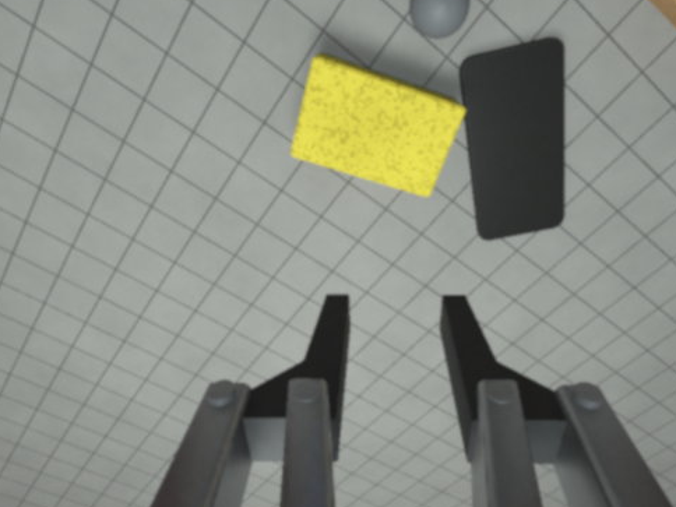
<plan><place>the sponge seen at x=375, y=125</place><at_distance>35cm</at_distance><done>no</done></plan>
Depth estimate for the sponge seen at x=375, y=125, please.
28.7cm

